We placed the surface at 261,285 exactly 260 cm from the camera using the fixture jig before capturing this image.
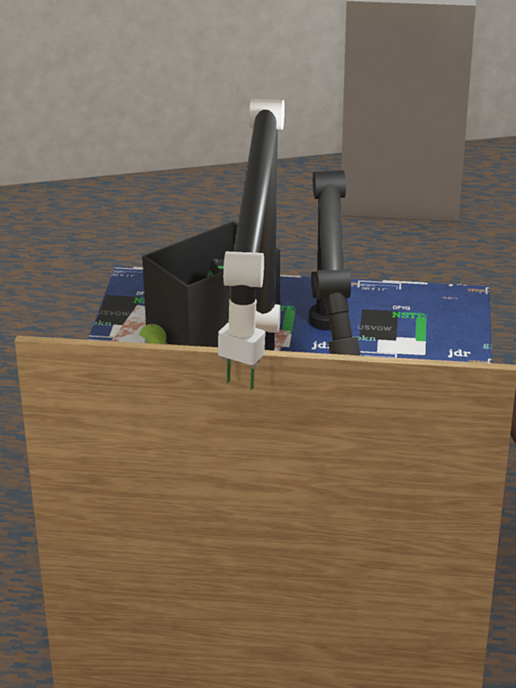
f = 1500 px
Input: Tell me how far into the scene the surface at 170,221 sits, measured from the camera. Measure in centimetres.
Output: 531
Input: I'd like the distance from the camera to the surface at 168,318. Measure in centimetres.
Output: 331
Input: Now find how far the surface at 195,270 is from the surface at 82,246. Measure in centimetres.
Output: 181
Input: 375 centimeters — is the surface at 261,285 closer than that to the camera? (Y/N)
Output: Y
